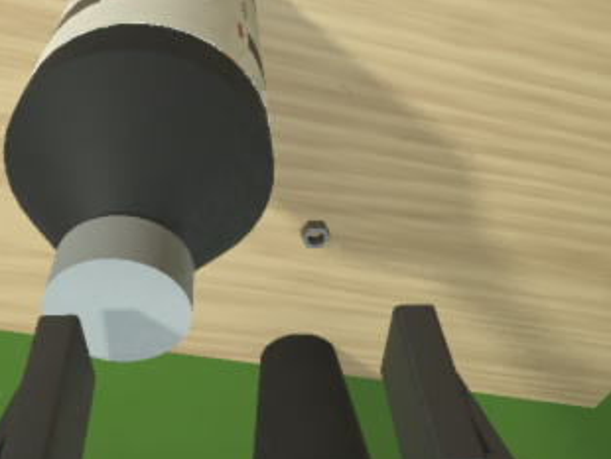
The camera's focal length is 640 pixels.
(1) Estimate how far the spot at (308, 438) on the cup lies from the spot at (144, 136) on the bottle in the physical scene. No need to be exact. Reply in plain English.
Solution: That's roughly 22 centimetres.
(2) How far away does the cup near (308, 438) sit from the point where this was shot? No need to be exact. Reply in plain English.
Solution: I'd estimate 31 centimetres.
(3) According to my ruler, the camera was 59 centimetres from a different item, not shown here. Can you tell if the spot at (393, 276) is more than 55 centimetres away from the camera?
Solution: no
